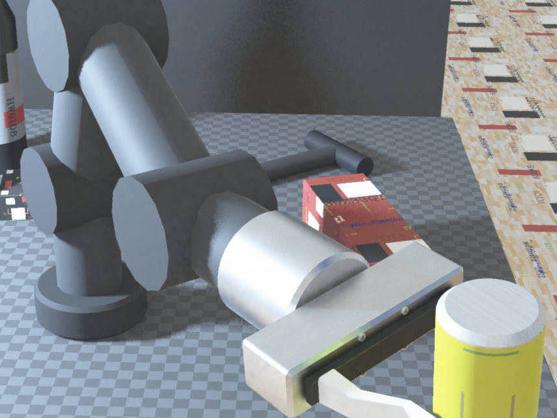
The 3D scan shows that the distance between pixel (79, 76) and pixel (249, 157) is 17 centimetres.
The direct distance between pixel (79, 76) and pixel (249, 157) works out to 17 centimetres.
